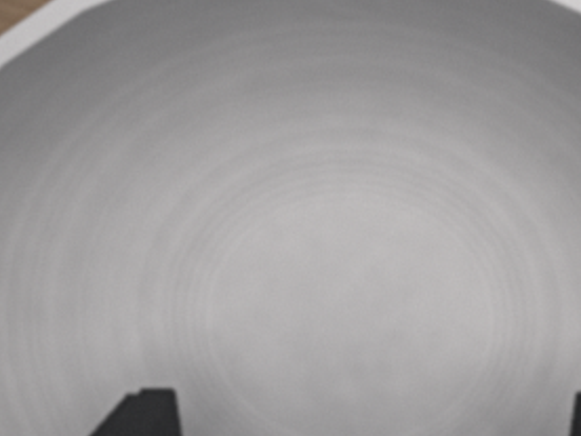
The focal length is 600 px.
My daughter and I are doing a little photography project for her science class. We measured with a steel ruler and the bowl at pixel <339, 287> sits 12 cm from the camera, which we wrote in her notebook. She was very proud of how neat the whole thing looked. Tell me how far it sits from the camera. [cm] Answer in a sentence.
The distance from the camera to the bowl at pixel <339, 287> is 12 cm.

